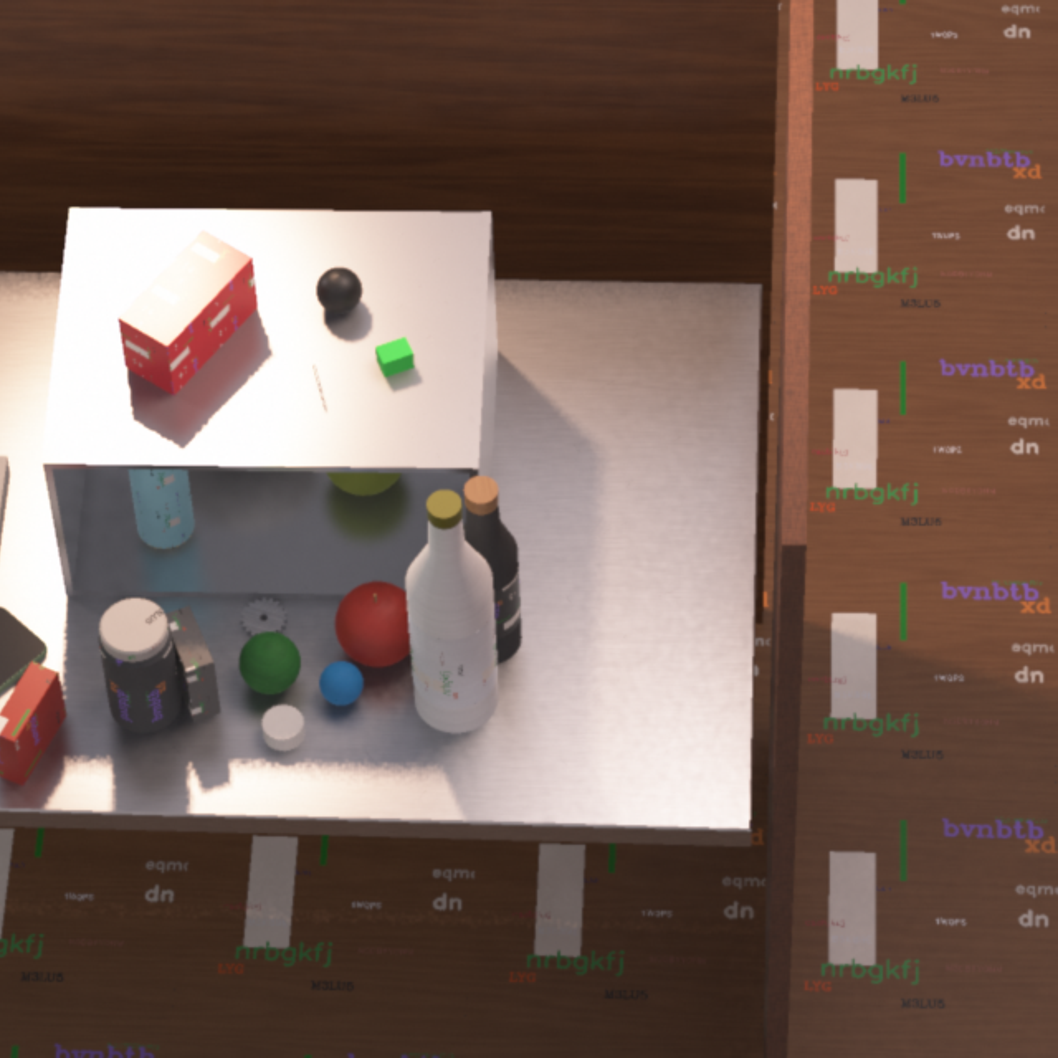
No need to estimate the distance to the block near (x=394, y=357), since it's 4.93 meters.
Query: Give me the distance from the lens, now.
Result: 4.93 meters
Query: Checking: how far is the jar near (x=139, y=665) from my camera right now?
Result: 4.89 meters
